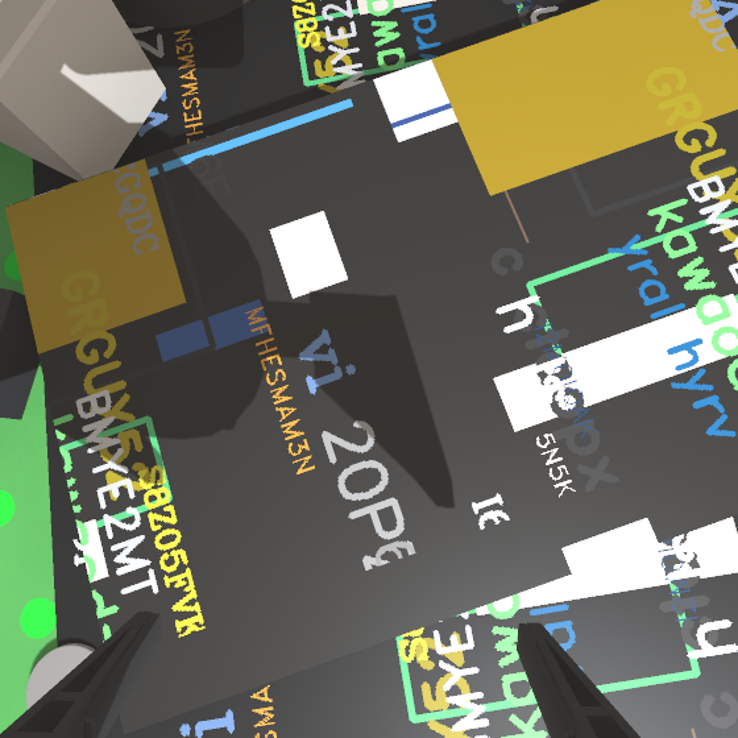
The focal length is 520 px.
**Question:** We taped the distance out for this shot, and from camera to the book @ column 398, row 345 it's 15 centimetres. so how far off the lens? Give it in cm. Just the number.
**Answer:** 15

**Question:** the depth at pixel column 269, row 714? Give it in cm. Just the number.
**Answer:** 15.1

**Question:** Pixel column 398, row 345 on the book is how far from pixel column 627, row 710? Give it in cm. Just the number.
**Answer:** 12.1

